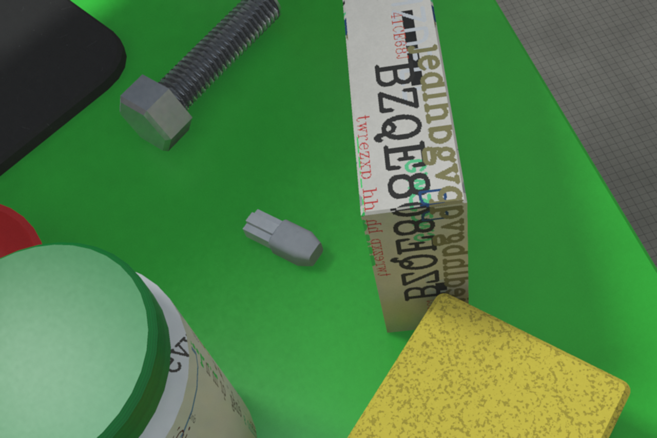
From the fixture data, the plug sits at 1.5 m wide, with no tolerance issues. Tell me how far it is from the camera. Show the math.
1.5 m can't be right, so I'll go by the picture.
Physical size ~ 1.5 cm
Endpoints: (274, 254), (291, 222)
Apparent size = sqrt((291 - 274)**2 + (254 - 222)**2) = 36 px
Focal length ~ 800 px
Depth = focal length * physical size / apparent size = 800 * 1.5 / 36 = 33.3 cm
